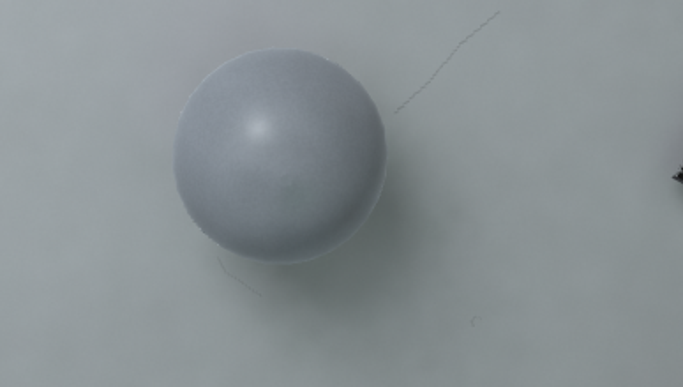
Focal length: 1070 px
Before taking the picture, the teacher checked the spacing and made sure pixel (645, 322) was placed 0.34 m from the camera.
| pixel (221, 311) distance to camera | 0.32 m |
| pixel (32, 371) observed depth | 0.32 m |
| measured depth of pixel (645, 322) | 0.34 m |
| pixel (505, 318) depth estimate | 0.33 m |
